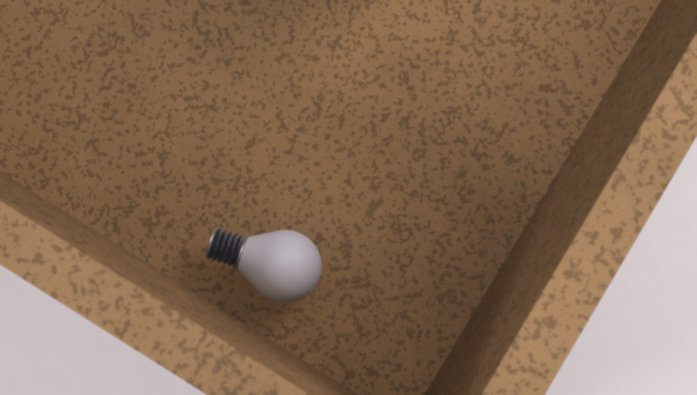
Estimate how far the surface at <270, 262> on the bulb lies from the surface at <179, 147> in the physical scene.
6 cm.
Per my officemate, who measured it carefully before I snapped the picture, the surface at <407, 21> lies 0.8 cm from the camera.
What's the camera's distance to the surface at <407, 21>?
I think there's been a mix-up: it looks like 40.2 cm, not 0.8 cm.
